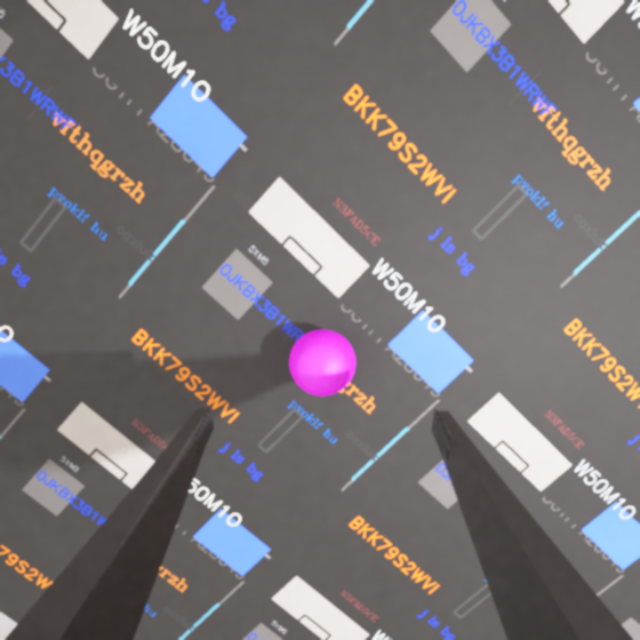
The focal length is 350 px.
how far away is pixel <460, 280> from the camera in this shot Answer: ~22.6 centimeters
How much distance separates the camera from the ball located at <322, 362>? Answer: ~19.5 centimeters
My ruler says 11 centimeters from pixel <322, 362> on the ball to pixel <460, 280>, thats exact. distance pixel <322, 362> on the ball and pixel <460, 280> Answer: 11 centimeters
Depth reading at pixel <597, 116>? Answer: ~21.8 centimeters
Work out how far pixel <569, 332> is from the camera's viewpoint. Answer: ~24.2 centimeters
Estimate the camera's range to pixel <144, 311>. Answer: ~24.1 centimeters
